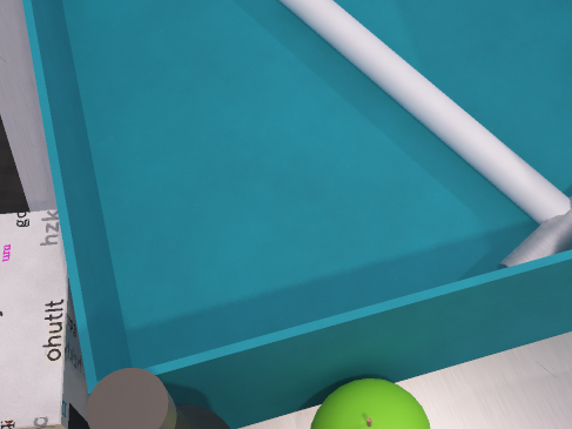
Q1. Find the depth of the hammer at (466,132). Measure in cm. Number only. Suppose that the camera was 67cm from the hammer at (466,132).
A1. 67

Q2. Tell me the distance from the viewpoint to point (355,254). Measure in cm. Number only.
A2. 66.4

